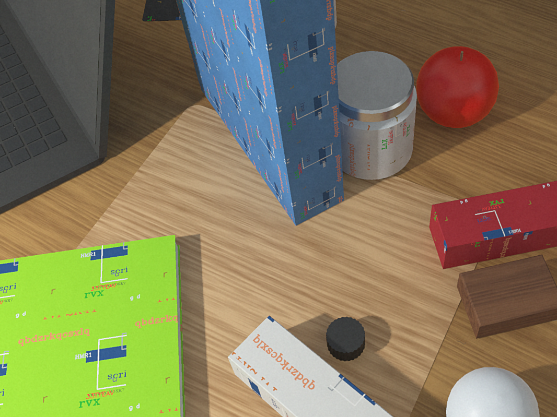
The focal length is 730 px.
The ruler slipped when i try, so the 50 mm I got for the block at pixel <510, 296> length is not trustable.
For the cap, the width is 31 mm.
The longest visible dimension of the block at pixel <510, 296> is 77 mm.
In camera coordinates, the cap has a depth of 586 mm.
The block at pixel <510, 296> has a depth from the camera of 592 mm.
